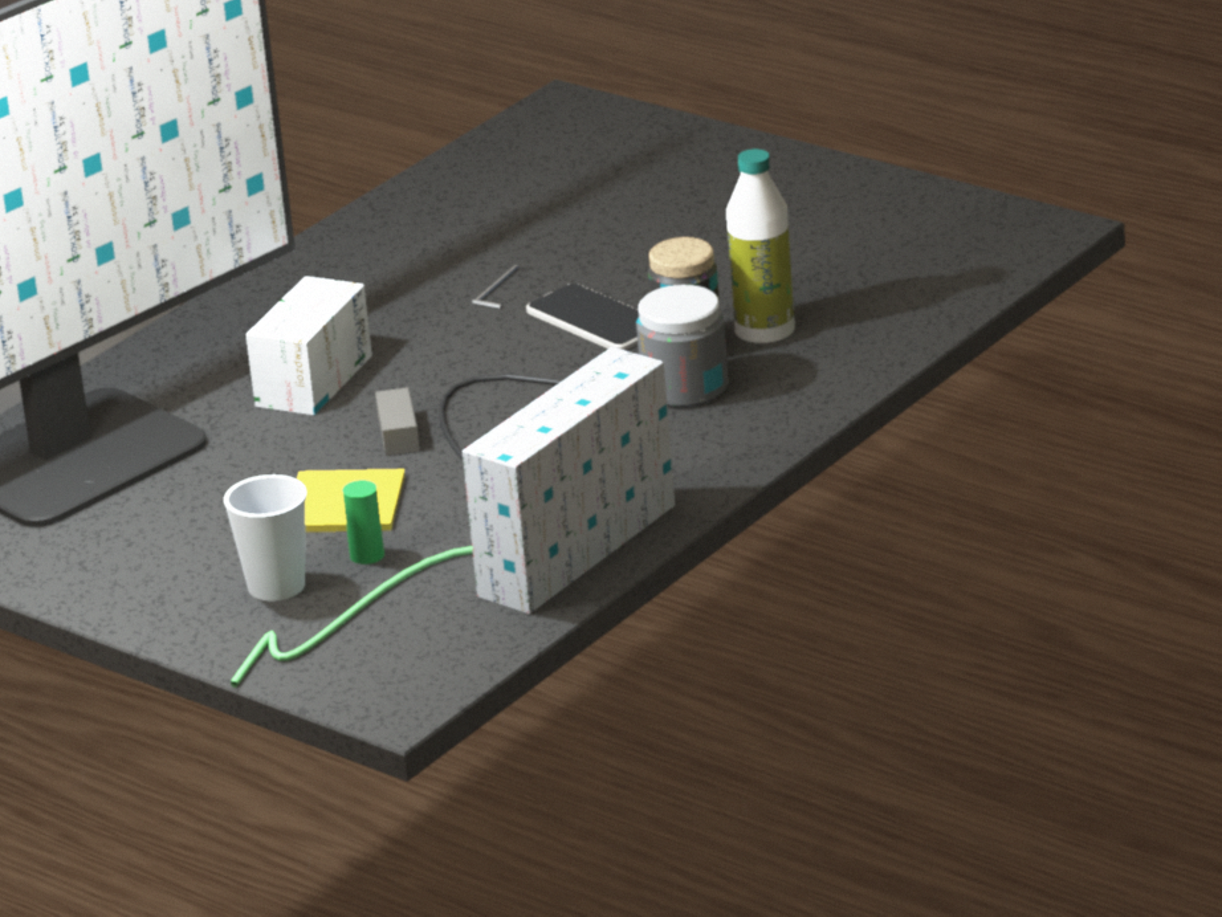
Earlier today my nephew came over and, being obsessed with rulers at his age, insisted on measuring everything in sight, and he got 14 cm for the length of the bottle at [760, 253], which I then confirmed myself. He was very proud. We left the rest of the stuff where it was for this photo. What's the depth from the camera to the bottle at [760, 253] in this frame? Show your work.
True size = 14.0 cm, as given
Edge pixels: (753, 149), (765, 341)
Size in the image = sqrt((765 - 753)**2 + (341 - 149)**2) = 192 px
Focal length ~ 4480 px
Depth = focal length * true size / size in the image = 4480 * 14.0 / 192 = 326.7 cm
